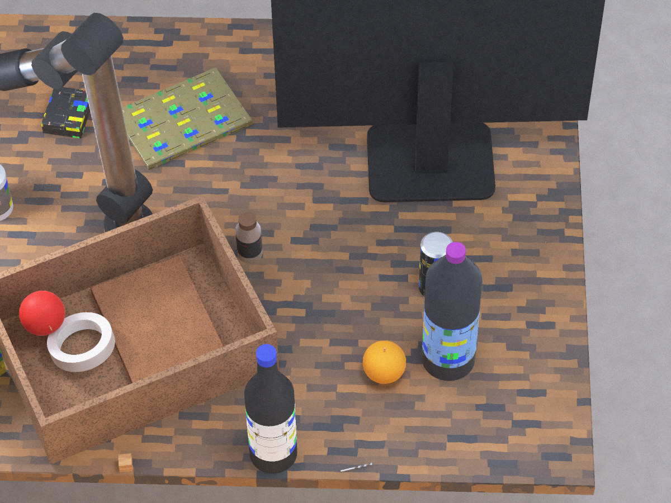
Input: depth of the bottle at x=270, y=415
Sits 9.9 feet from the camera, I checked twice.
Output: 9.9 feet.
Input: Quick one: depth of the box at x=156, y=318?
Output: Around 10.9 feet.
